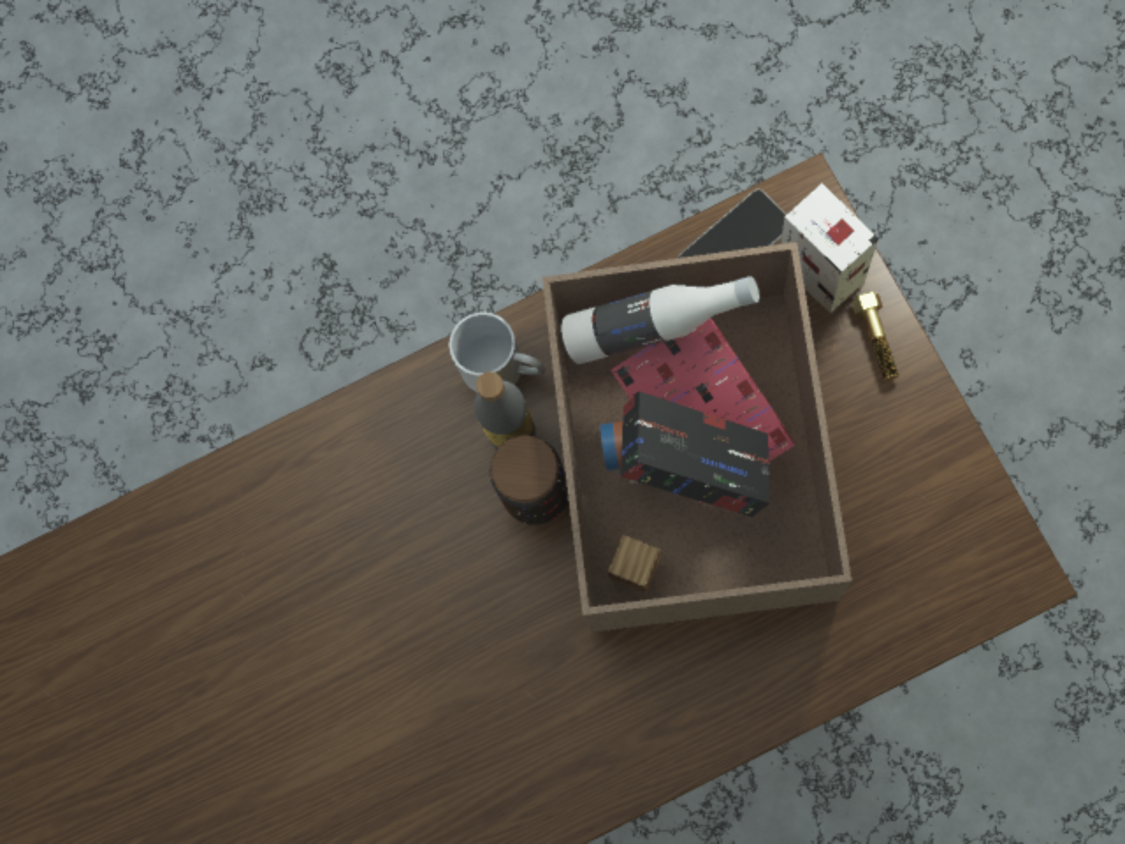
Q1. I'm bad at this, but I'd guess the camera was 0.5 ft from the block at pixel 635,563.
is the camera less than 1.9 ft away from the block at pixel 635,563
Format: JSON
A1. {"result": false}

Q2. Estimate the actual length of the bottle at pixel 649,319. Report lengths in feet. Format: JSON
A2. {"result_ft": 0.8}

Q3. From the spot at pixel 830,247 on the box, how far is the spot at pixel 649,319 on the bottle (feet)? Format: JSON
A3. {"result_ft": 0.8}

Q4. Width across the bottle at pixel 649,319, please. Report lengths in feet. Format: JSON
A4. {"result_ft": 0.2}

